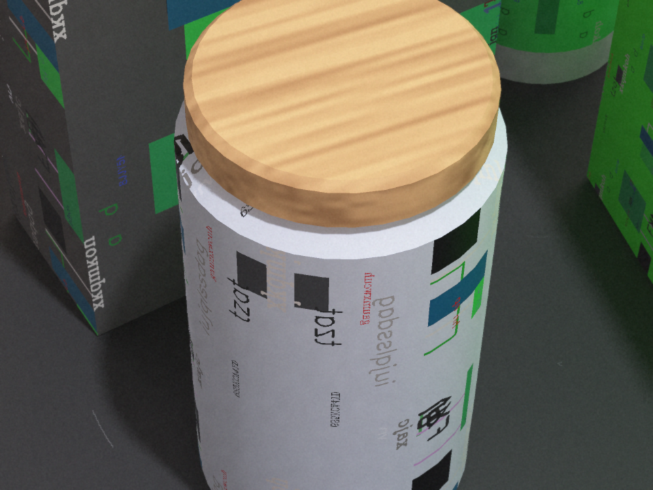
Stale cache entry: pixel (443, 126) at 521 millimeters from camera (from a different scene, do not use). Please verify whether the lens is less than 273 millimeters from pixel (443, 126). no
